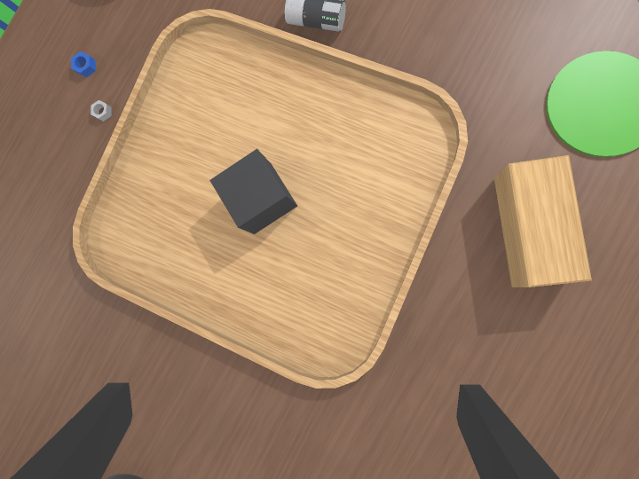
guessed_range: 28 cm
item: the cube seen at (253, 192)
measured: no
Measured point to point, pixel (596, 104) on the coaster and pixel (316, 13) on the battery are 24.7 cm apart.
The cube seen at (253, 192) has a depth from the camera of 36.7 cm.
